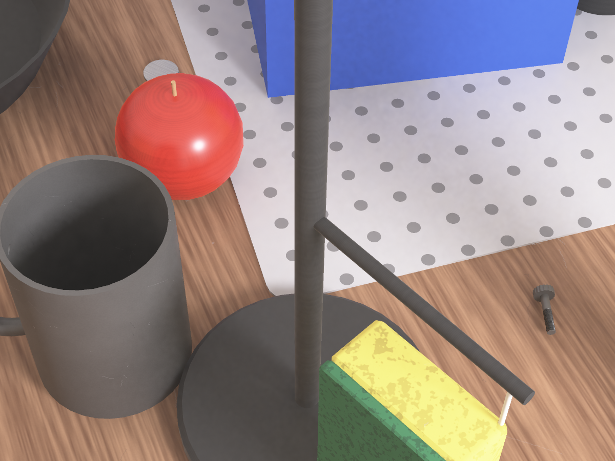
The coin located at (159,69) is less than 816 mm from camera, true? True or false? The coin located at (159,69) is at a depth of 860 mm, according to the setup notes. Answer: False
